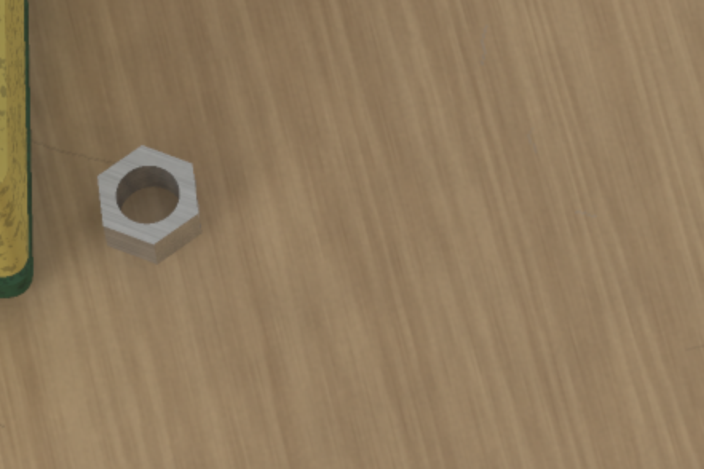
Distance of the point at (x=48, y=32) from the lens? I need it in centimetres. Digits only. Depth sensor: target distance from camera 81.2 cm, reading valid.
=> 81.2
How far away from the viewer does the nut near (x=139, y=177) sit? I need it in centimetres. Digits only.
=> 79.9
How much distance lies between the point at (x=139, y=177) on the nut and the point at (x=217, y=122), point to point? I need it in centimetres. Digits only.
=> 1.4
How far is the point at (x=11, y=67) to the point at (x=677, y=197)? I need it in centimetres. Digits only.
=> 9
